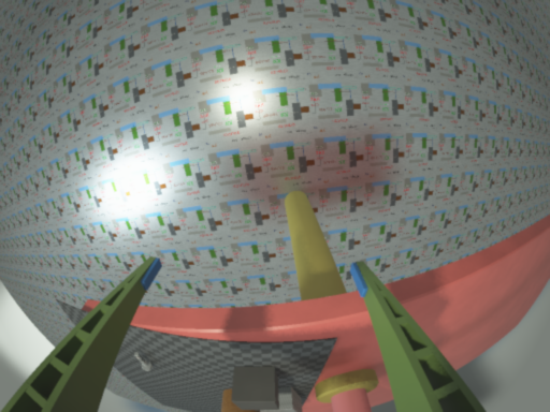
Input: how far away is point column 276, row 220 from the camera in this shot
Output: approx. 0.846 metres
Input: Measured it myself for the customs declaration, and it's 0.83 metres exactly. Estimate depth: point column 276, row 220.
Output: 0.83 metres
